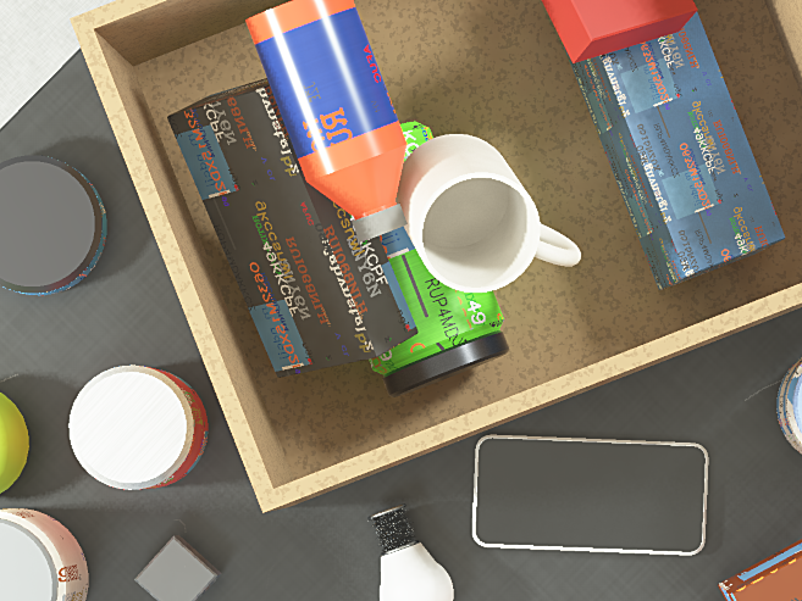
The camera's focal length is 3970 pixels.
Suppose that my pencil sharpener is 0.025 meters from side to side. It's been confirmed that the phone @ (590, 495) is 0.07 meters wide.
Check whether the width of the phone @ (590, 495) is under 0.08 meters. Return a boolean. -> true
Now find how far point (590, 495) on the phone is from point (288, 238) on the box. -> 0.26 meters
